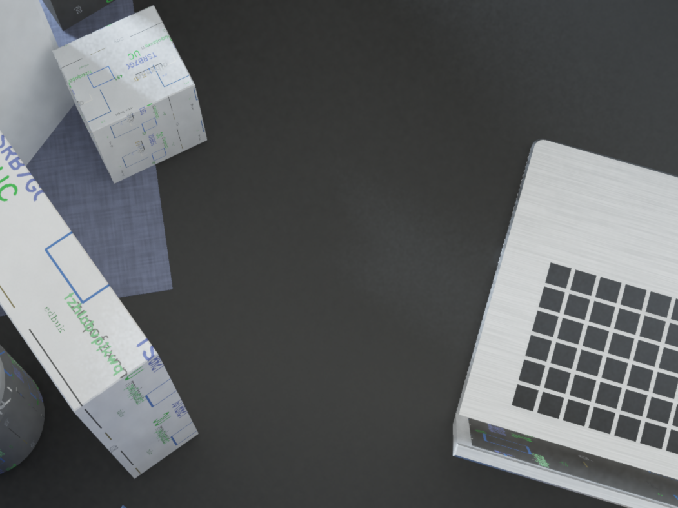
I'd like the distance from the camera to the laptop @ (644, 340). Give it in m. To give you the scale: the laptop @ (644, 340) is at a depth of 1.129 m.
1.129 m

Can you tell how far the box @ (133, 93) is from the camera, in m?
roughly 1.071 m

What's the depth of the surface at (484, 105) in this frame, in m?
roughly 1.191 m

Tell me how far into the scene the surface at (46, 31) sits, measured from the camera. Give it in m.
roughly 1.064 m

